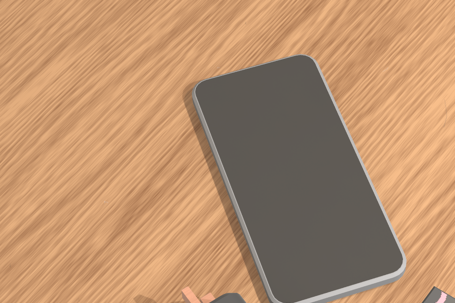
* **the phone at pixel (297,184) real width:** 7.5 cm
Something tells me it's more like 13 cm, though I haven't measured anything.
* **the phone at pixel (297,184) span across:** 7.5 cm
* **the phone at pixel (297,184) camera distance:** 75.6 cm
